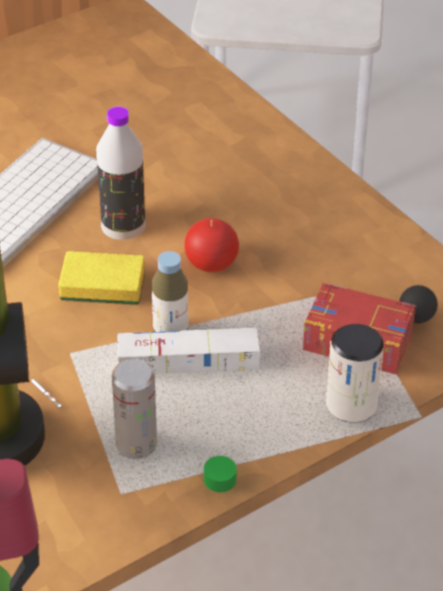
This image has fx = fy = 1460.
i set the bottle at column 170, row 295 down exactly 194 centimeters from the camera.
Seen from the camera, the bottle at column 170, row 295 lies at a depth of 194 centimeters.
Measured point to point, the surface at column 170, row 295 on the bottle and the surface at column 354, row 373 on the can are 27 centimeters apart.
